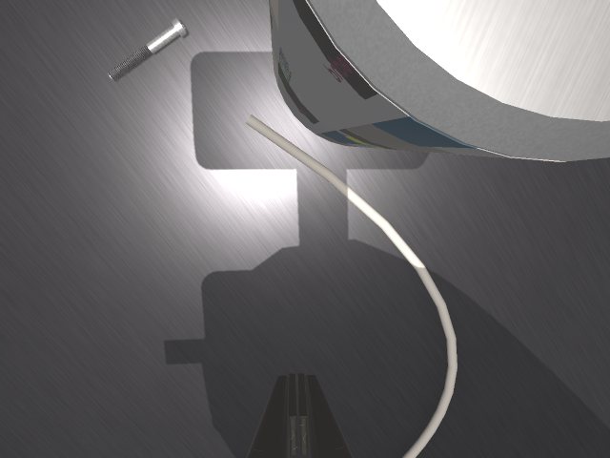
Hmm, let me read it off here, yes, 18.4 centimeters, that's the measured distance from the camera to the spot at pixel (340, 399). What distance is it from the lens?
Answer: 18.4 centimeters
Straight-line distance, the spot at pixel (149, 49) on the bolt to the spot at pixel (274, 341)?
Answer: 12.6 centimeters
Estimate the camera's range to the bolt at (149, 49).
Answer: 14.3 centimeters
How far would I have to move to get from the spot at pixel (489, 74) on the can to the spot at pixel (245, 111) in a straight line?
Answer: 12.7 centimeters
